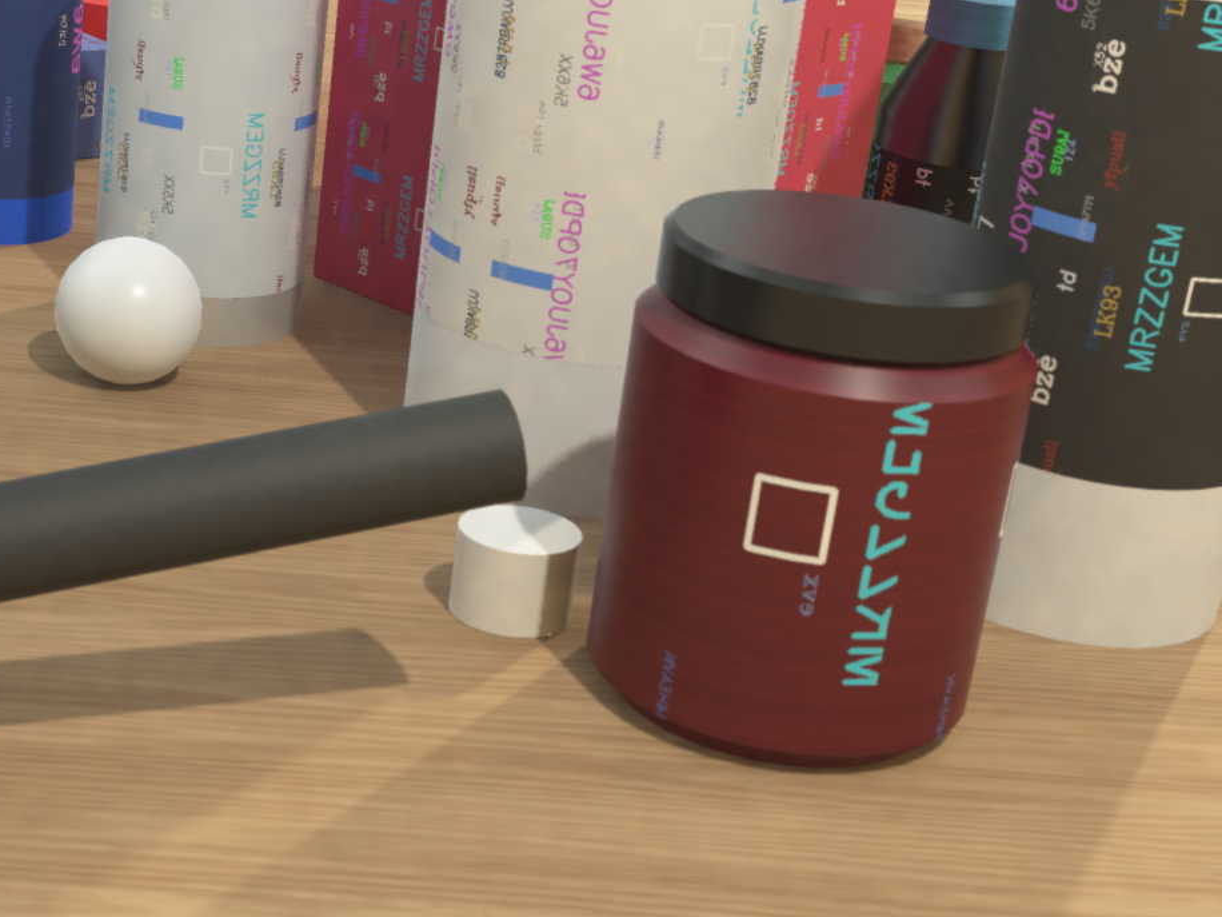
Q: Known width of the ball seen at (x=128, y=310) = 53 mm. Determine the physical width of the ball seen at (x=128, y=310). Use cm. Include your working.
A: True size = 5.3 cm, as given
No estimate is needed, so the answer is 5.3 cm.
